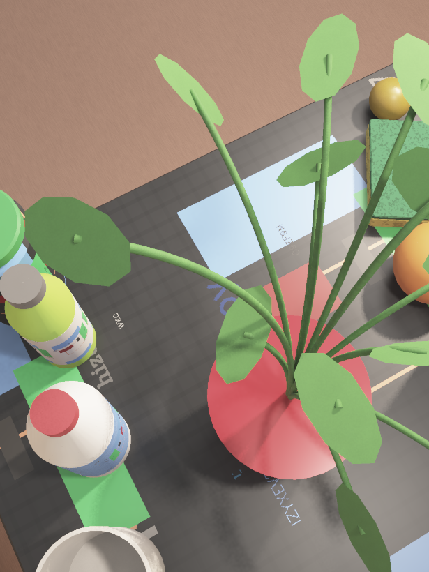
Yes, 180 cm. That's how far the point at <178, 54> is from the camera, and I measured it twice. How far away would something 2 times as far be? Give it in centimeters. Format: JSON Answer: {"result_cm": 360}
